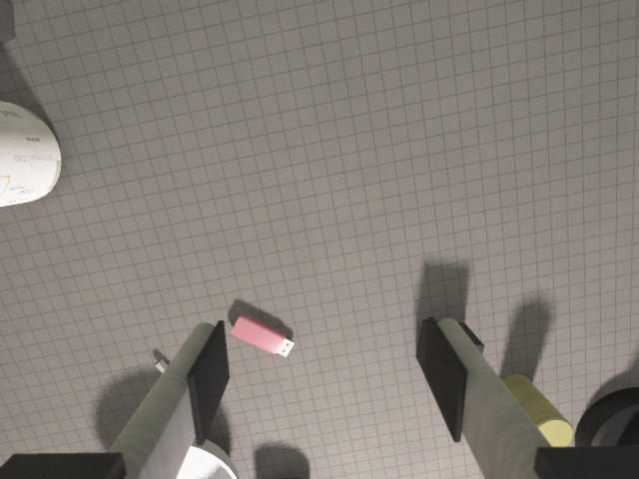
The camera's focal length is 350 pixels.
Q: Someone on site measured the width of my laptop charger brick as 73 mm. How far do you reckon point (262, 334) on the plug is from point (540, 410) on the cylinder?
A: 209 mm
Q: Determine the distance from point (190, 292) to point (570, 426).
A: 289 mm
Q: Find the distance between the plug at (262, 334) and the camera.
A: 268 mm
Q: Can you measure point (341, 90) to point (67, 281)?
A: 247 mm
